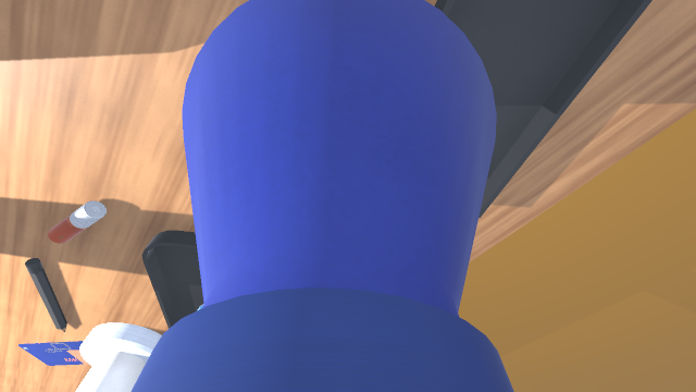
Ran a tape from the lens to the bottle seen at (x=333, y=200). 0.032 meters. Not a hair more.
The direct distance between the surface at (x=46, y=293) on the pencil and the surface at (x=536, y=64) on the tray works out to 0.554 meters.
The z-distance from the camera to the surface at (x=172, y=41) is 0.2 meters.
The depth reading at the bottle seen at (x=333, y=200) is 0.032 meters.
